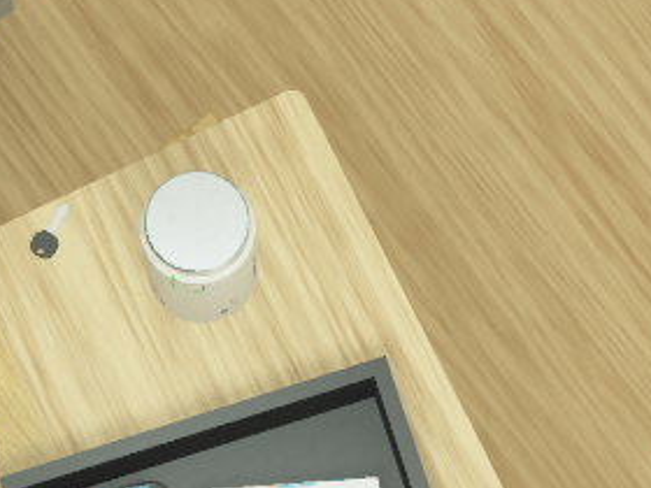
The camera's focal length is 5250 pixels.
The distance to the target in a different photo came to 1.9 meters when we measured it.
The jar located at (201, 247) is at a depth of 3.8 meters.
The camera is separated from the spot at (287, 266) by 4 meters.
